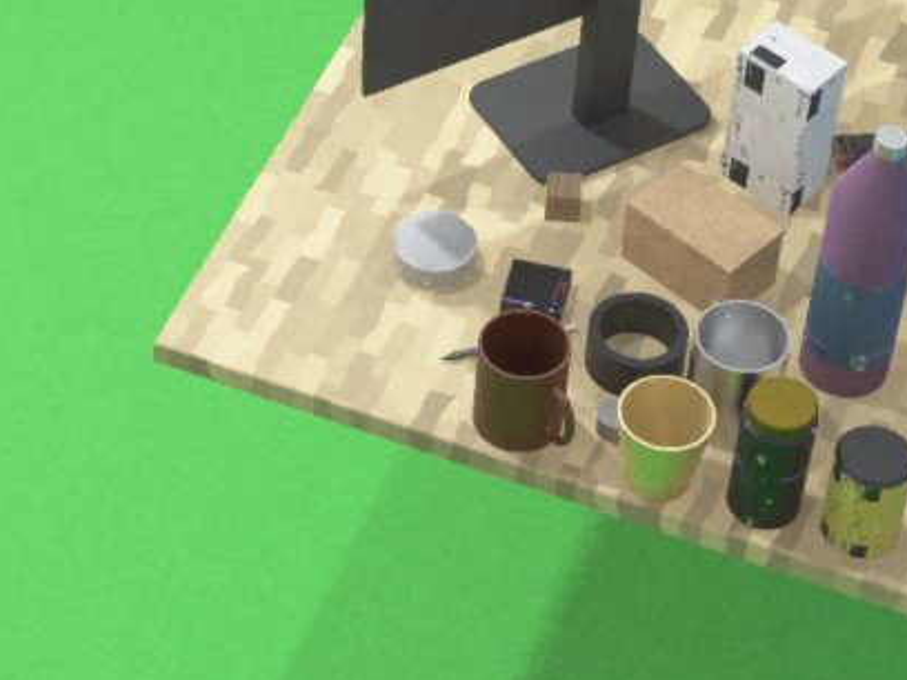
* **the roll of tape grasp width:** 0.1 m
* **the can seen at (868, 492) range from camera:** 2.61 m
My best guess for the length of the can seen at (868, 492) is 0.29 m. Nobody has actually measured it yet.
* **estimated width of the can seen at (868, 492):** 0.07 m
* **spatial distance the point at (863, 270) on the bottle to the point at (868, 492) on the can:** 0.21 m
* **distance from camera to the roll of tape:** 2.86 m
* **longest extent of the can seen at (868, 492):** 0.12 m
